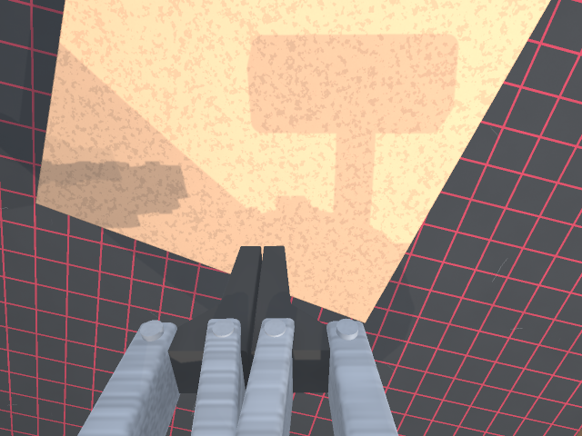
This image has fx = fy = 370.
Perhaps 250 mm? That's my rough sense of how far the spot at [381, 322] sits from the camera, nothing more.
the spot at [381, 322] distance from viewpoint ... 294 mm.
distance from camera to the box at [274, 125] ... 167 mm.
